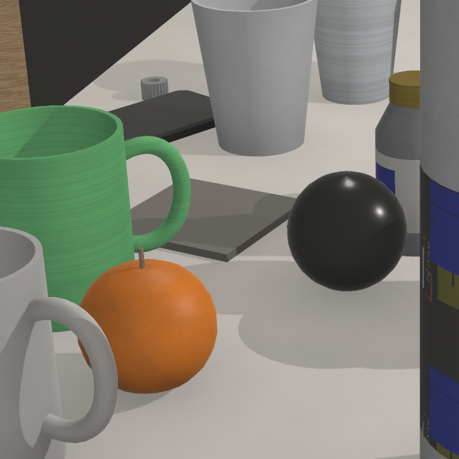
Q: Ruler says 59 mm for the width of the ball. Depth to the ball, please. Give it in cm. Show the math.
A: Physical size = 5.9 cm (given)
Opposite edges: (304, 188), (388, 273)
Apparent size = sqrt((388 - 304)**2 + (273 - 188)**2) = 120 px
Focal length ~ 1400 px
Depth = focal length * physical size / apparent size = 1400 * 5.9 / 120 = 68.8 cm
